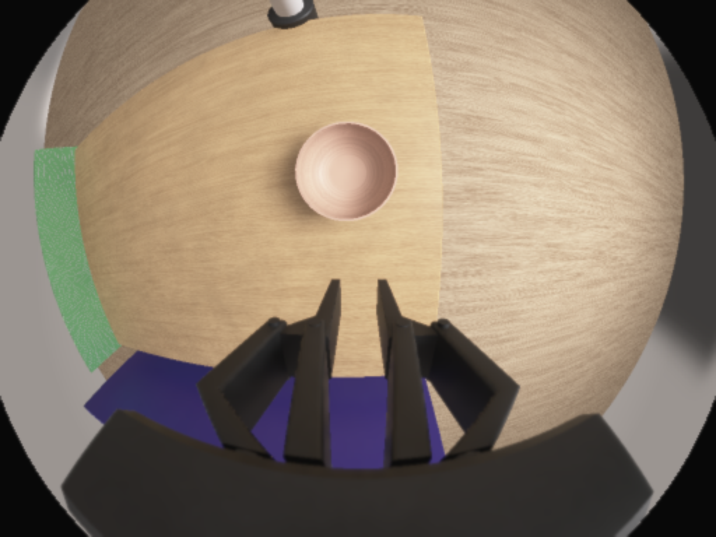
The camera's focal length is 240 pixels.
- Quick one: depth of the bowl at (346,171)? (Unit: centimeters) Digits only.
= 35.3
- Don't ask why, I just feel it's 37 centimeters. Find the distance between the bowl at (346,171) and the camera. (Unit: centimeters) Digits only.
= 35.3
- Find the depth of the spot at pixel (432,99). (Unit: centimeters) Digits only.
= 30.9
